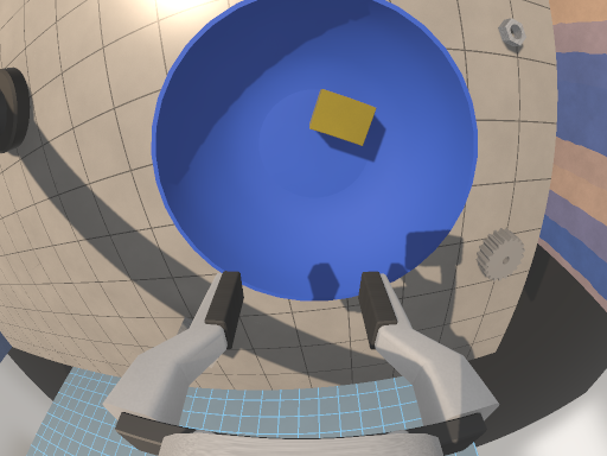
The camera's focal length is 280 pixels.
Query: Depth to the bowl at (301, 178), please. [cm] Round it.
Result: about 19 cm
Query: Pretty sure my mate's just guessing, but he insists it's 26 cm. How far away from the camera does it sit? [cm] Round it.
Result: about 19 cm
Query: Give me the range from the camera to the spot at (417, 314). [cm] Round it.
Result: about 26 cm
